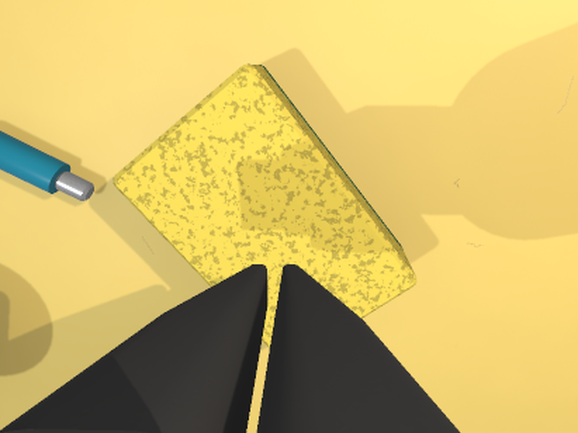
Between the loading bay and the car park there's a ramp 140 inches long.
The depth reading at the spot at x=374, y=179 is 7.1 inches.
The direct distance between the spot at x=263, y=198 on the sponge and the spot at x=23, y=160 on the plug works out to 4.2 inches.
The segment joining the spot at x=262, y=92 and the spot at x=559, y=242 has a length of 6.1 inches.
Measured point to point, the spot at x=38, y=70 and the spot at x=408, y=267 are 6.9 inches apart.
